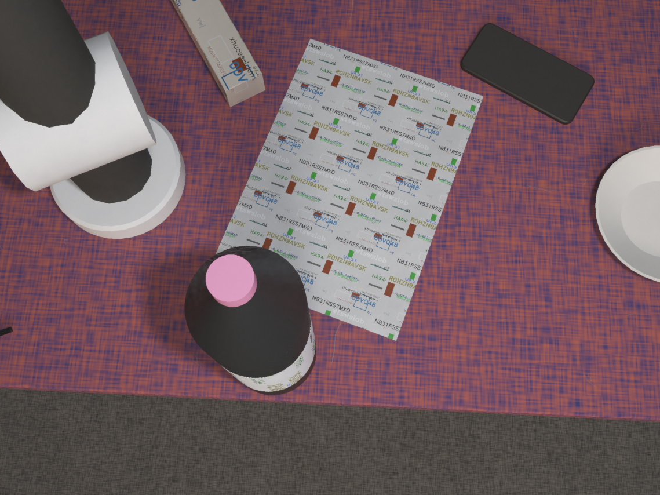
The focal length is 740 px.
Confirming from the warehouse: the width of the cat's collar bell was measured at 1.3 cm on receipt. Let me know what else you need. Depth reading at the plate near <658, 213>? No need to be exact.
79 cm.

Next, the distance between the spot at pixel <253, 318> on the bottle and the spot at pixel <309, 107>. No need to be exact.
40 cm.

